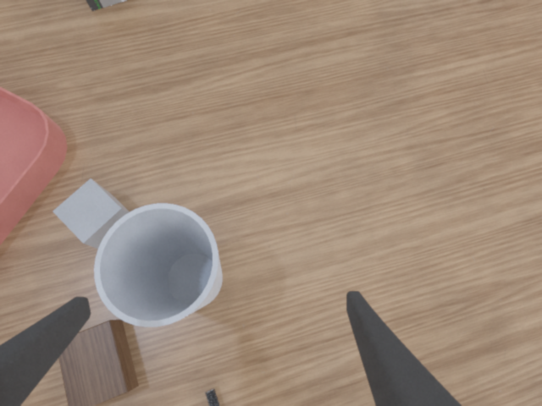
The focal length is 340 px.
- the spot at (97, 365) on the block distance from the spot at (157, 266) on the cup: 0.08 m
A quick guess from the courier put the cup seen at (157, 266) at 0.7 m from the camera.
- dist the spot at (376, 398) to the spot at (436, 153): 0.27 m
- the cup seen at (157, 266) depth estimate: 0.25 m
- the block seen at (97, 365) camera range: 0.24 m
